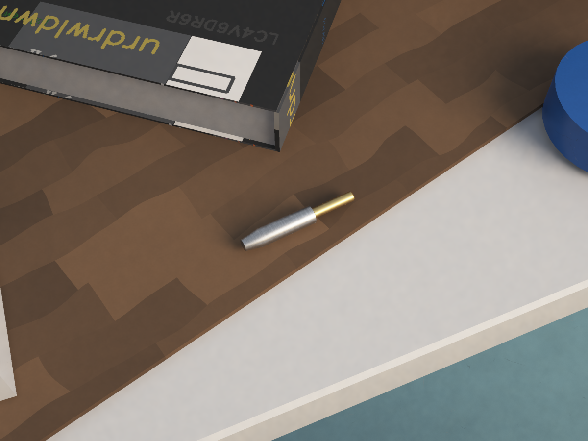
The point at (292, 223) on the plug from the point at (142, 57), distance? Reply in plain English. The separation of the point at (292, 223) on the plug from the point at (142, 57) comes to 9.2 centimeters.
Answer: Based on your figure, 9.2 centimeters.
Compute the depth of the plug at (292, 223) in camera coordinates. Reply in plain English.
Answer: The depth is 29 centimeters.
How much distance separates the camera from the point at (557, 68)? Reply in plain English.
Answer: 31.6 centimeters from the camera.
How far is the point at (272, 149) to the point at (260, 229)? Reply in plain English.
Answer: I get 4.3 centimeters.
